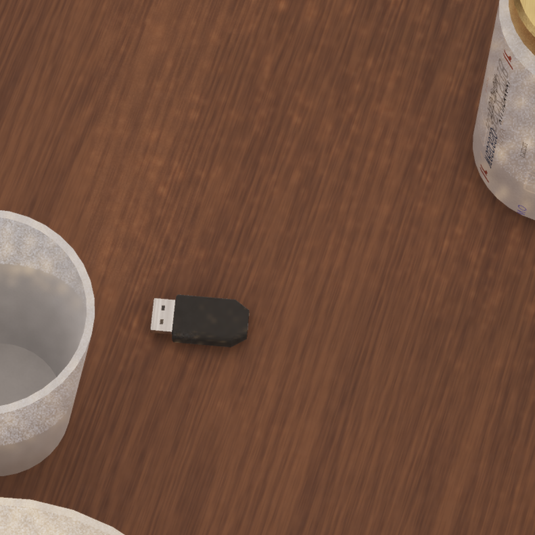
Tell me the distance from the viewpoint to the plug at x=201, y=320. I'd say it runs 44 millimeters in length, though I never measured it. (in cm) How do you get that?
Actual span ≈ 3.9 cm
Edge pixels: (152, 316), (247, 324)
Apparent span = √((247 - 152)² + (324 - 316)²) = 95 px
Focal length ≈ 2770 px
Depth = focal length · actual span / apparent span = 2770 · 3.9 / 95 = 113.7 cm
